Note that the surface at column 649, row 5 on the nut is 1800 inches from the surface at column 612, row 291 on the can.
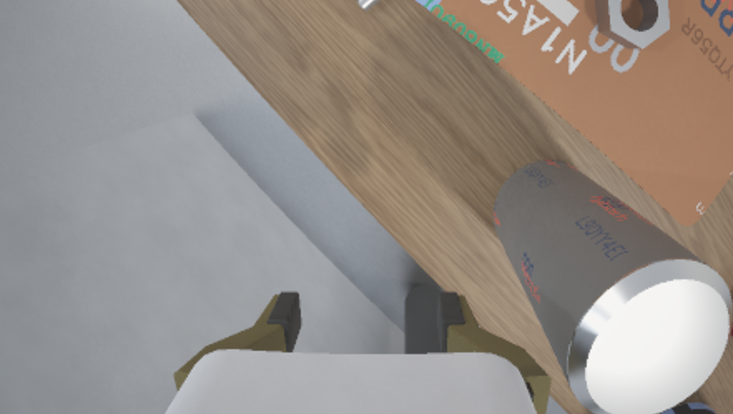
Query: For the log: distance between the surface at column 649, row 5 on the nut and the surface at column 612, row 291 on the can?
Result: I think there's been a mix-up: it looks like 6.4 inches, not 1800 inches.
